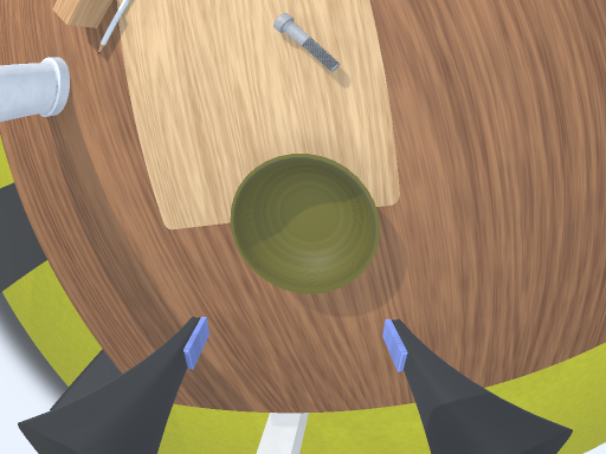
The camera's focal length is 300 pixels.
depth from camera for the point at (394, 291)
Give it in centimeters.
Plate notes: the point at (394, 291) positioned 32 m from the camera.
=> I think there's been a mix-up: it looks like 32.2 centimetres, not 32 m.
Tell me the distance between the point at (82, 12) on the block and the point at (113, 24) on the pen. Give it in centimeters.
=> 4.5 centimetres
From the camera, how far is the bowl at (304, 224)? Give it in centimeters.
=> 30.4 centimetres
